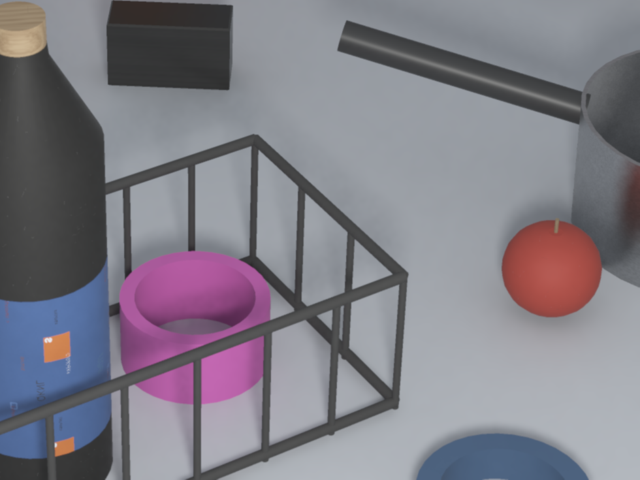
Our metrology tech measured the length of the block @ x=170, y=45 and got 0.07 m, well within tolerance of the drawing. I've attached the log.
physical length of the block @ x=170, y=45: 0.07 m
